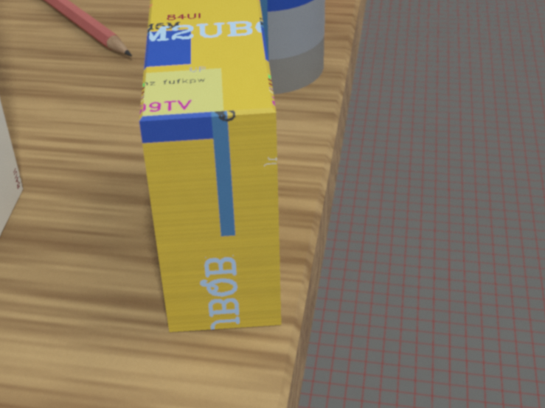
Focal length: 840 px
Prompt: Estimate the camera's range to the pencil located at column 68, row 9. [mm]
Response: Roughly 369 mm.

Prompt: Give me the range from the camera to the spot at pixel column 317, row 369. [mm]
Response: Roughly 1087 mm.

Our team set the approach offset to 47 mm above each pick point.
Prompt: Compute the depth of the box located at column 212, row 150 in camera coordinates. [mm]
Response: Roughly 189 mm.

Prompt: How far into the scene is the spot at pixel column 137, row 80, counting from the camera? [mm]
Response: Roughly 331 mm.

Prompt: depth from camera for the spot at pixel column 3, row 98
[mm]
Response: Roughly 324 mm.

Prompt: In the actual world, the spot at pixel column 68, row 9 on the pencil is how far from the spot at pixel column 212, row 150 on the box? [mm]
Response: Roughly 209 mm.

